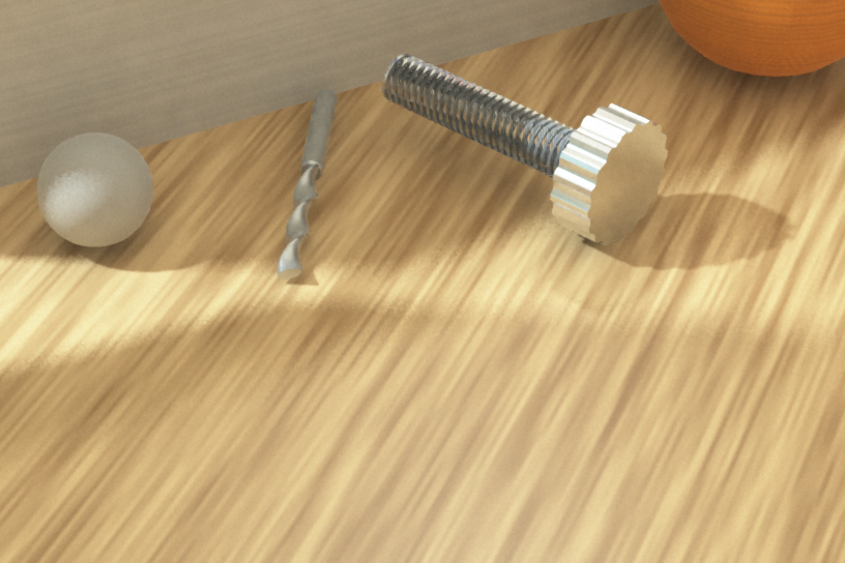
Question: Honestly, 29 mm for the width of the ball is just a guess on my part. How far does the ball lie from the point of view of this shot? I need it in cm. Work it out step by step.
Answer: True span ~ 3.1 cm
Endpoints: (37, 189), (152, 189)
Apparent span = 152 - 37 = 115 px
Focal length ~ 2300 px
Distance = focal length * true span / apparent span = 2300 * 3.1 / 115 = 62.0 cm
